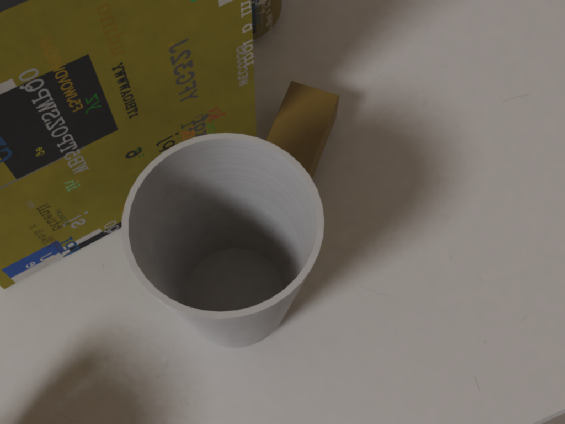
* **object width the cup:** 9 cm.
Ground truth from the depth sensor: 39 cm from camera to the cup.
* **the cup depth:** 39 cm.
